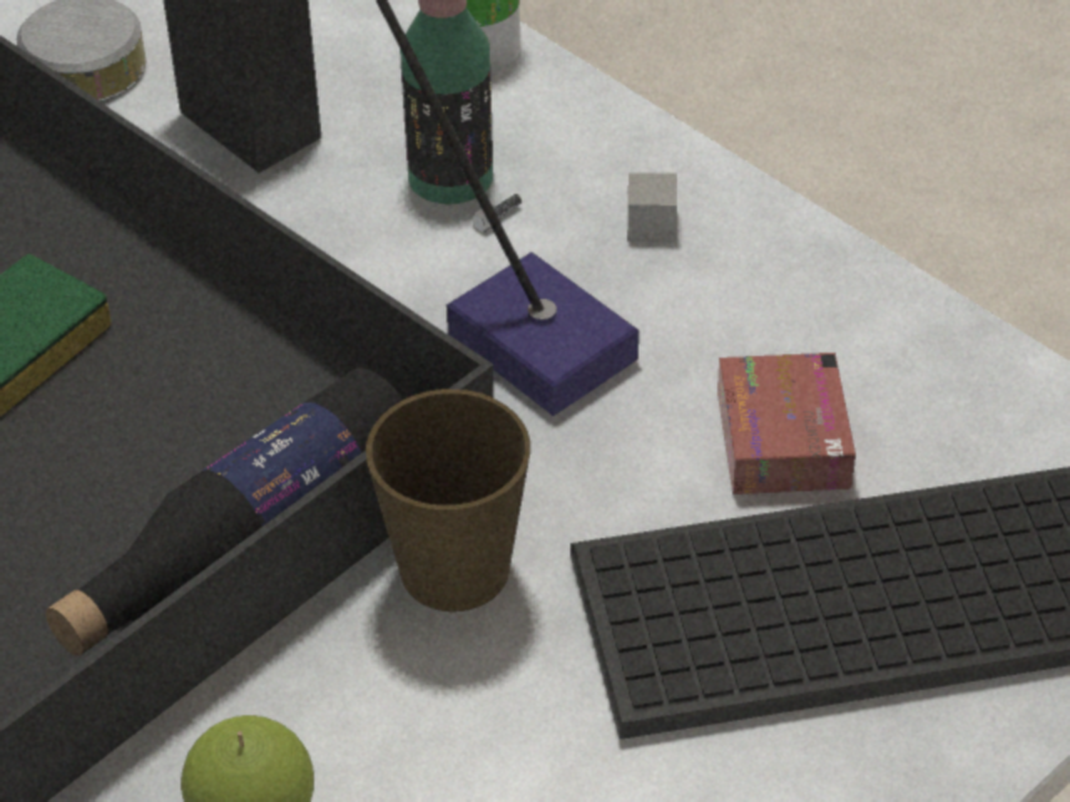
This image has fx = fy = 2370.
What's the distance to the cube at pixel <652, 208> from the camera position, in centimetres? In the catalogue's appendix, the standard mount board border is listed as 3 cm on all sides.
150 cm.
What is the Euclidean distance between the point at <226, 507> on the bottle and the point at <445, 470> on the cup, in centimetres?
13 cm.
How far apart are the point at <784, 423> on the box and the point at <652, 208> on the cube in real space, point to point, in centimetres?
20 cm.
